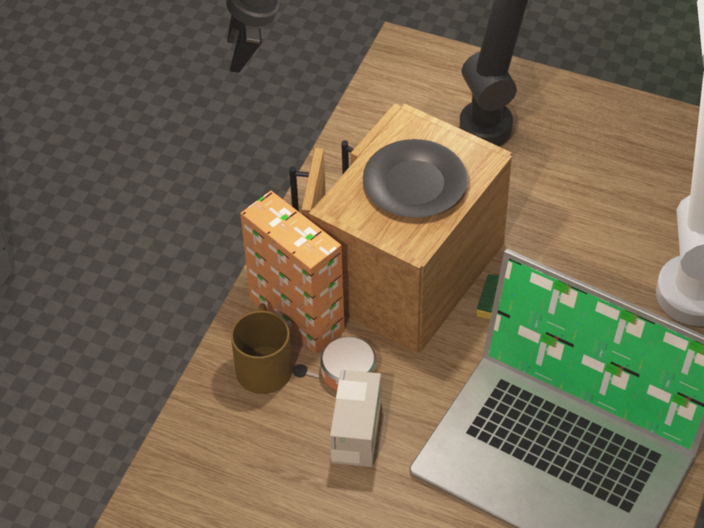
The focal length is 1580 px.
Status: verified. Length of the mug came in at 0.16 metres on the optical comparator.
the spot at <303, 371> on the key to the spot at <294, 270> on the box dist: 0.23 metres
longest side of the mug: 0.16 metres
